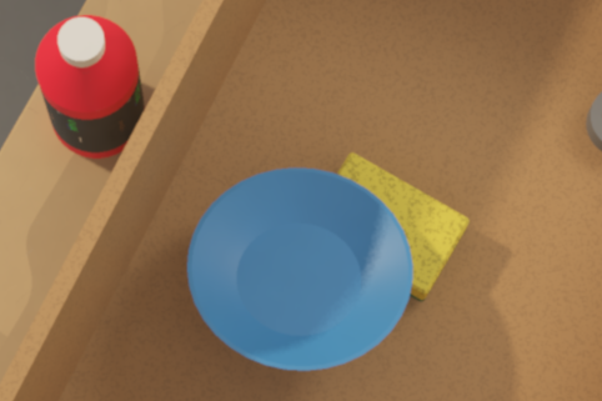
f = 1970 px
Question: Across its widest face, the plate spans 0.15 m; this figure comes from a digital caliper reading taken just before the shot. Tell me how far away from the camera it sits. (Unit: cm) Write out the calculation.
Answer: True size: about 15.0 cm (given)
Endpoints: (187, 269), (411, 269)
Size in the image = 411 - 187 = 224 px
Distance = focal length * true size / size in the image = 1970 * 15.0 / 224 = 131.9 cm
